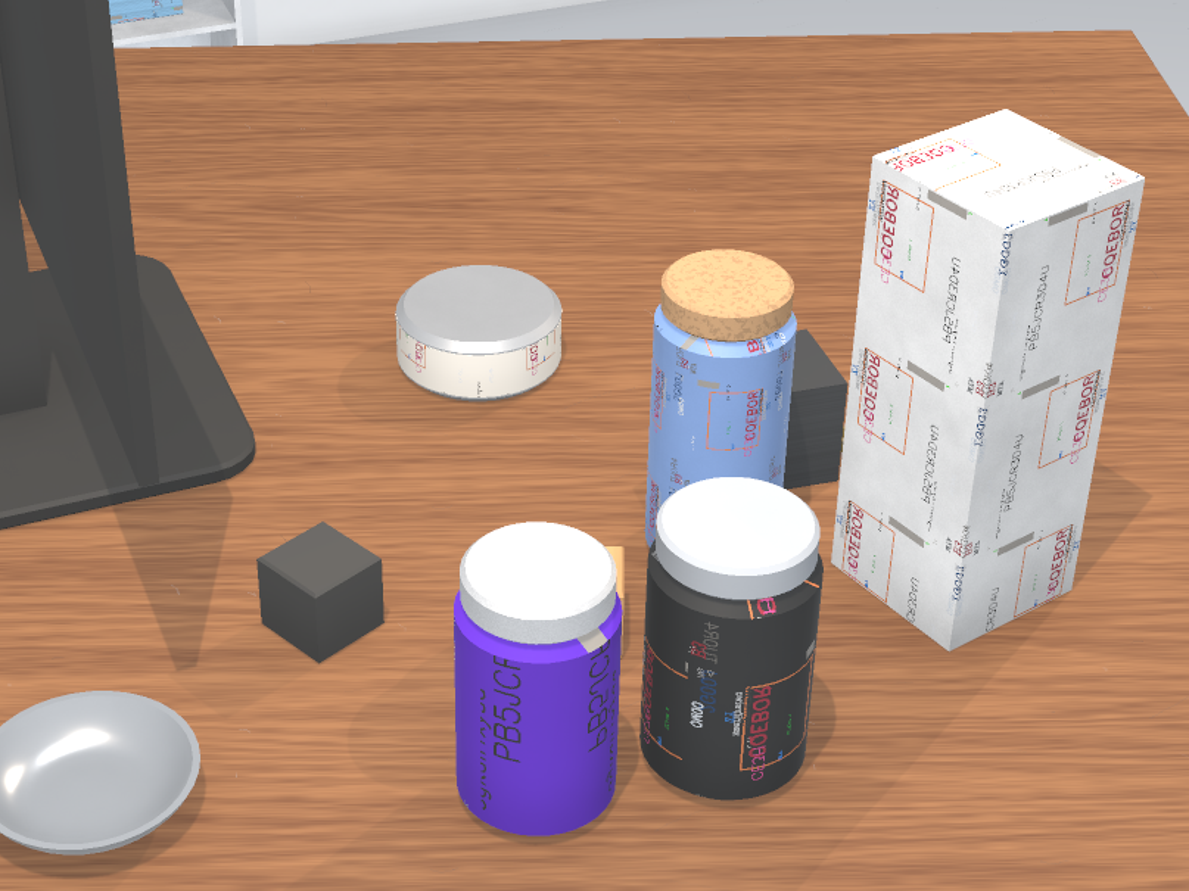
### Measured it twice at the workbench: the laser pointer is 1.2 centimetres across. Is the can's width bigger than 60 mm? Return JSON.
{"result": true}

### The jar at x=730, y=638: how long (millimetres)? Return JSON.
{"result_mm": 126}

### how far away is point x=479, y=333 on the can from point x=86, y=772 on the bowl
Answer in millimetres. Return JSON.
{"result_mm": 324}

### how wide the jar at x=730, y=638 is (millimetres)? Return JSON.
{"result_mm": 64}

